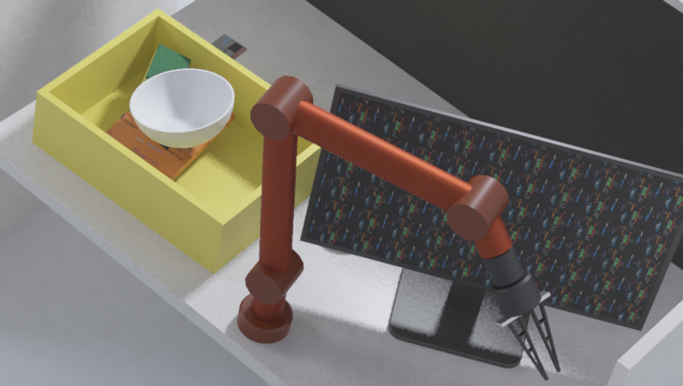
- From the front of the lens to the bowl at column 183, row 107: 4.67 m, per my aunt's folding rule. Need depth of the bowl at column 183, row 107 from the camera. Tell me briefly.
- The bowl at column 183, row 107 has a depth from the camera of 4.67 m.
